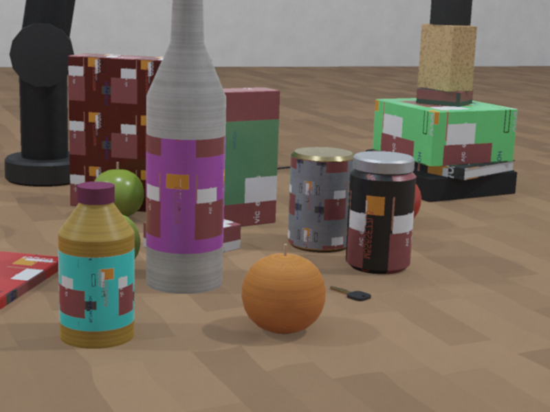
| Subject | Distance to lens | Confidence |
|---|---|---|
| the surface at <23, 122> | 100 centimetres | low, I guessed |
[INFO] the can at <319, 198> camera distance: 104.5 centimetres.
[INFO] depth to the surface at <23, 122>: 136.4 centimetres.
